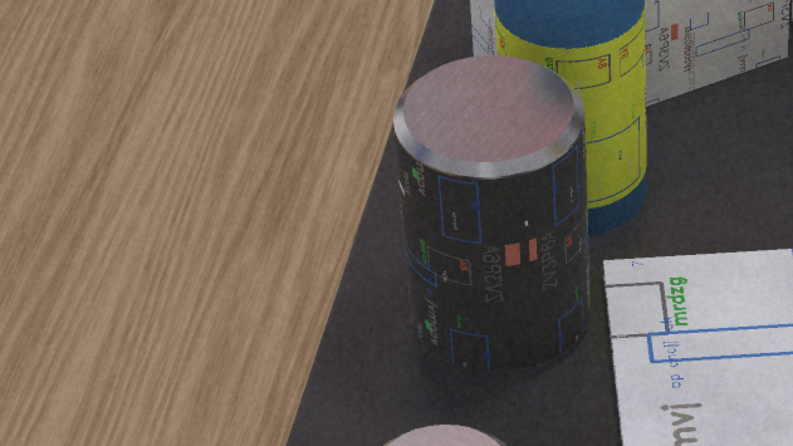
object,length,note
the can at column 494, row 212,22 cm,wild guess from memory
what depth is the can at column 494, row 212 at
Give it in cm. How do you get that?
Physical size ≈ 12.6 cm
Edges: (487, 55), (496, 372)
Apparent size = √((496 − 487)² + (372 − 55)²) = 317 px
Focal length ≈ 2840 px
Distance = focal length × physical size / apparent size = 2840 × 12.6 / 317 = 112.9 cm
